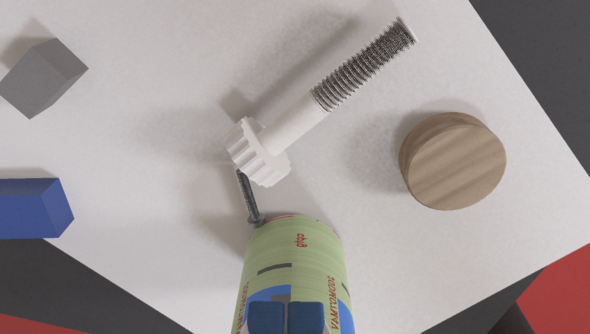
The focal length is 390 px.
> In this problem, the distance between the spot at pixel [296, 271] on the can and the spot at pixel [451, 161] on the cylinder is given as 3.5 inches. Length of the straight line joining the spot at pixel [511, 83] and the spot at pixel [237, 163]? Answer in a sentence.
Going straight from the spot at pixel [511, 83] to the spot at pixel [237, 163] covers 5.2 inches.
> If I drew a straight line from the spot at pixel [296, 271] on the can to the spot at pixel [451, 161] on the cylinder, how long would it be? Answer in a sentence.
The distance from the spot at pixel [296, 271] on the can to the spot at pixel [451, 161] on the cylinder is 3.5 inches.
